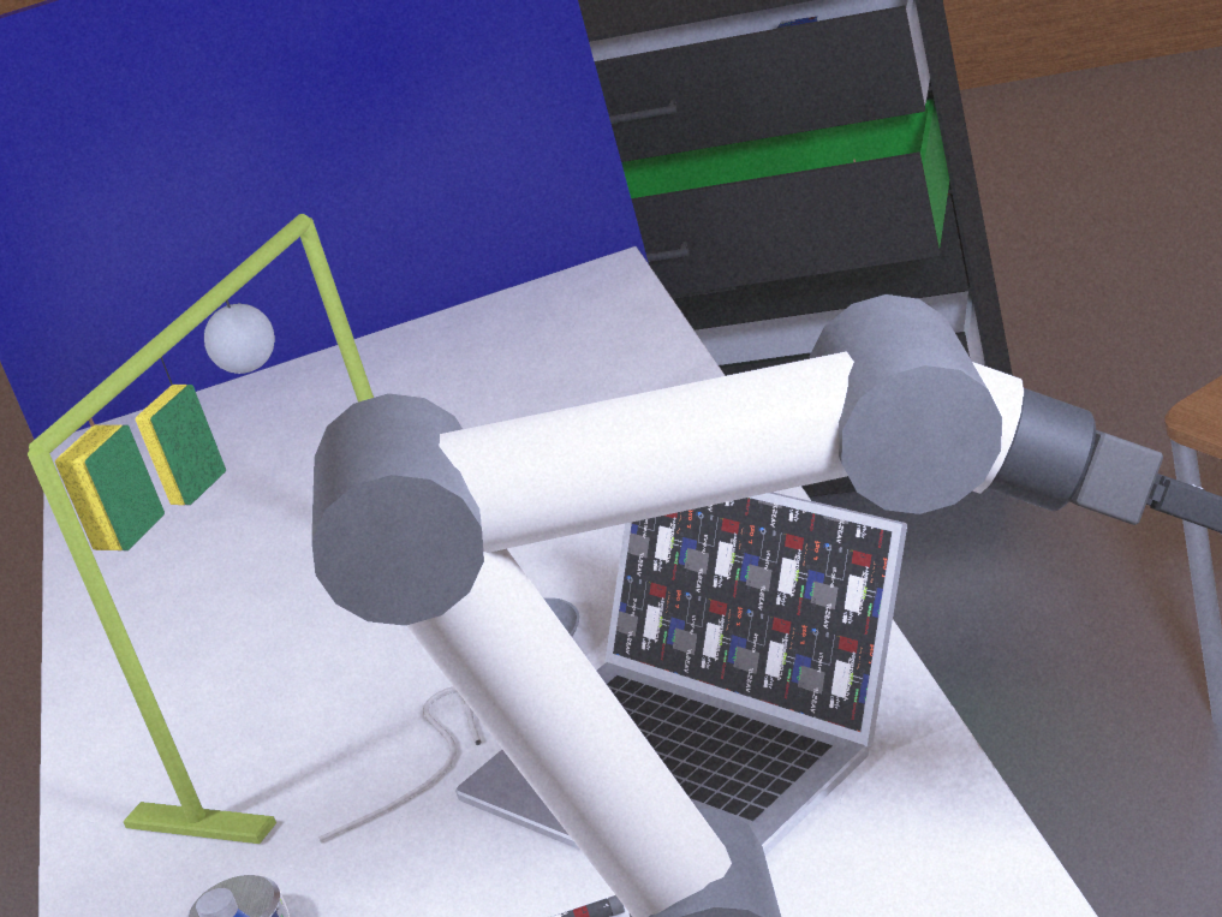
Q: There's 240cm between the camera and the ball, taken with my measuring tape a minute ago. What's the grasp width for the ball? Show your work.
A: Distance ~ 240.0 cm (given)
Opposite edges: (204, 338), (274, 338)
Span in pixels = 274 - 204 = 70 px
Focal length ~ 2210 px
Actual span = distance * span in pixels / focal length = 240.0 * 70 / 2210 = 7.6 cm
